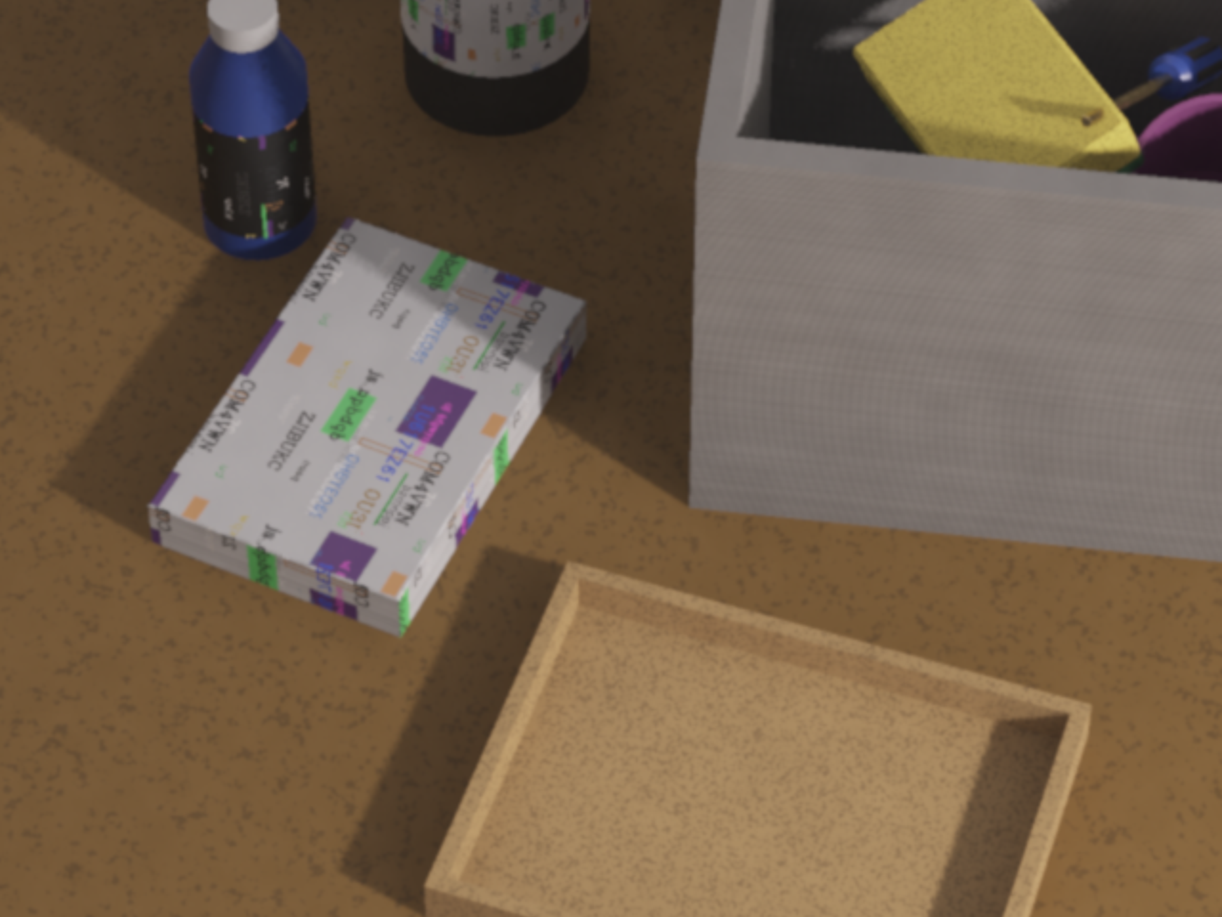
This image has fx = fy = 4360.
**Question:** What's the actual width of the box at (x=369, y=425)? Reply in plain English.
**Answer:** Measured across, the box at (x=369, y=425) comes to 0.4 ft.

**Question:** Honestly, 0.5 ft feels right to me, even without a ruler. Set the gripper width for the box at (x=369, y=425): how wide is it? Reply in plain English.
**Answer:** The span of the box at (x=369, y=425) from edge to edge is 0.4 ft.

